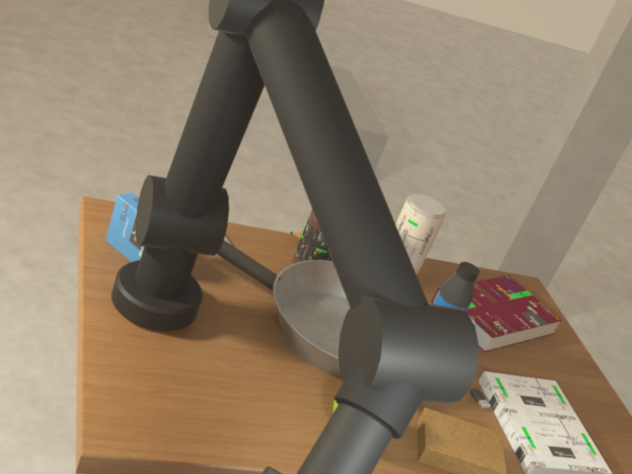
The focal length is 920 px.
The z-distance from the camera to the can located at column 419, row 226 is 141.8 centimeters.
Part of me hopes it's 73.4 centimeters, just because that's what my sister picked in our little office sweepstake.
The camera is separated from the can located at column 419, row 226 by 141.8 centimeters.
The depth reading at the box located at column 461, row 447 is 111.2 centimeters.
